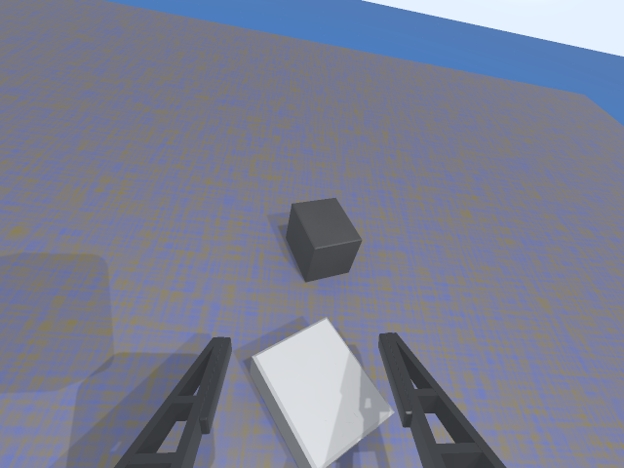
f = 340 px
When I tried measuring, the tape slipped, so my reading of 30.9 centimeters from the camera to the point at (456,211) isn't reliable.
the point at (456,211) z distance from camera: 24.7 centimeters.
